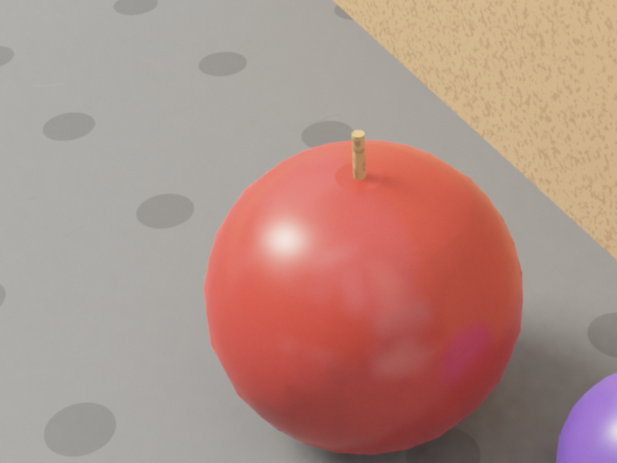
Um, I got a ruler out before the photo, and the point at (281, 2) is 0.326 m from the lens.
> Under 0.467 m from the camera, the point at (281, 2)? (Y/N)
Y.
